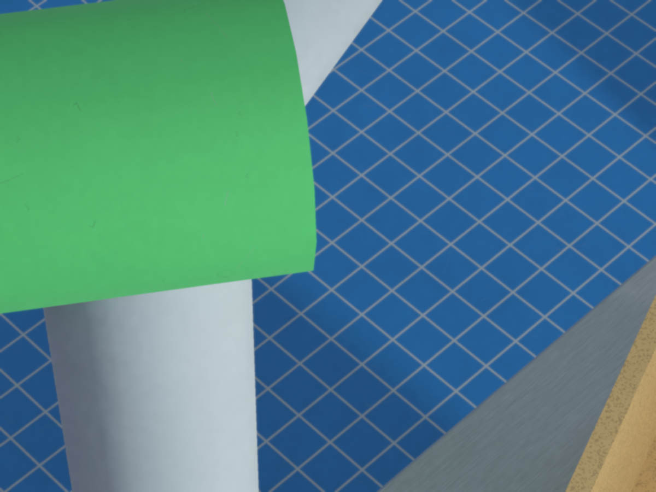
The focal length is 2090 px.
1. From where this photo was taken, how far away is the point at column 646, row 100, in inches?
87.4 inches
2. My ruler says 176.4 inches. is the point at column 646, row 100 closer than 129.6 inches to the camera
No
